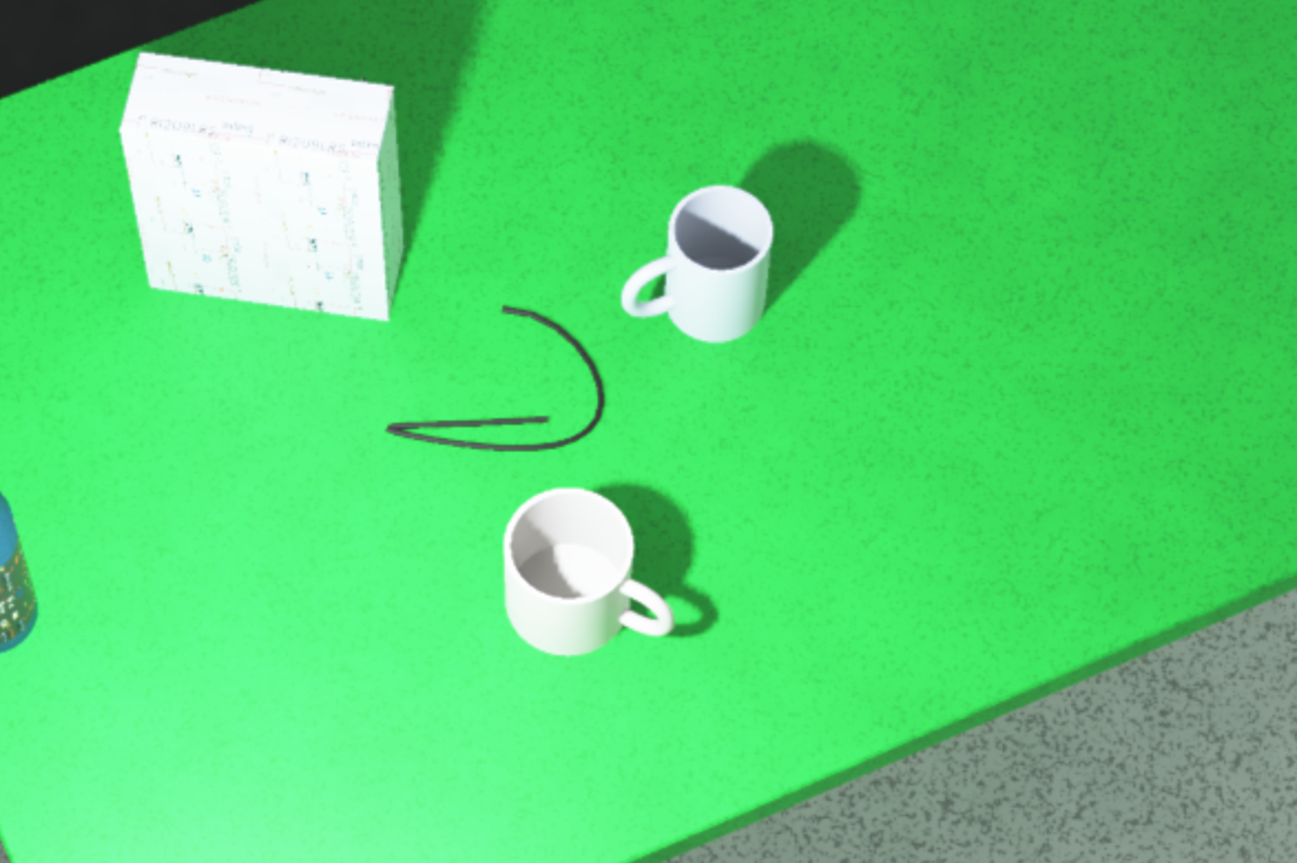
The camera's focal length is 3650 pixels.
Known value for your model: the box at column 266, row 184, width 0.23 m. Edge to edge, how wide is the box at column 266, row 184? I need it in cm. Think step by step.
True size = 23.0 cm, as given
So the width is 23.0 cm.
